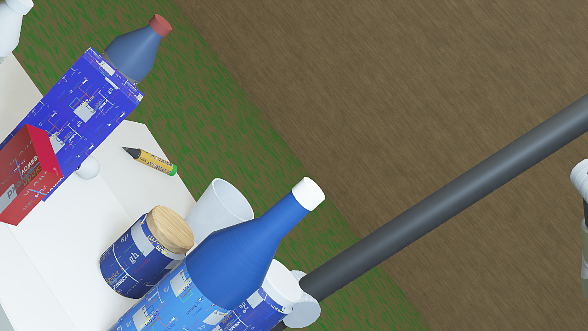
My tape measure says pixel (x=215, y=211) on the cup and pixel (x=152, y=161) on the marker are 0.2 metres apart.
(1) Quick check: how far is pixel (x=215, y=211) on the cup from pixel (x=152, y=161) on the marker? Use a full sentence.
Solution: The straight-line distance between pixel (x=215, y=211) on the cup and pixel (x=152, y=161) on the marker is 0.2 metres.
